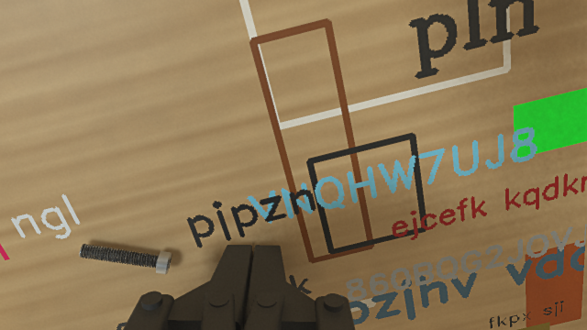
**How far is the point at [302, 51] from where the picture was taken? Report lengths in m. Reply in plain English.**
The range from the camera to the point at [302, 51] is 0.101 m.

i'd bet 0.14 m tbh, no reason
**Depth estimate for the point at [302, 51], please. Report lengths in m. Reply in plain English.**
The camera depth at the point at [302, 51] is 0.101 m.

